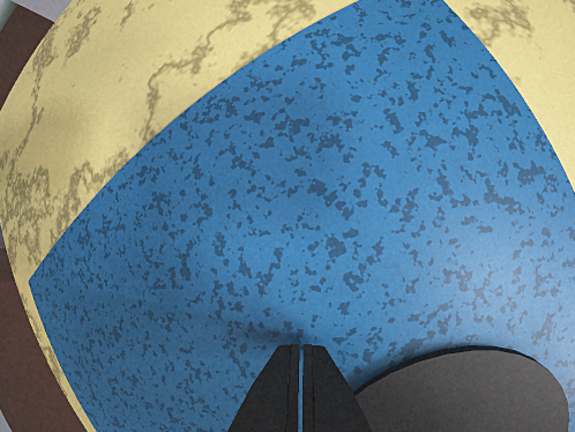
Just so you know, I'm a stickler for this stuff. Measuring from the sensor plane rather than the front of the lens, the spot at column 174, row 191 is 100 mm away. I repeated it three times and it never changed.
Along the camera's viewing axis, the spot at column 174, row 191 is 100 mm out.
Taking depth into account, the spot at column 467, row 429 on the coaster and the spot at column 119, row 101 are 177 mm apart.
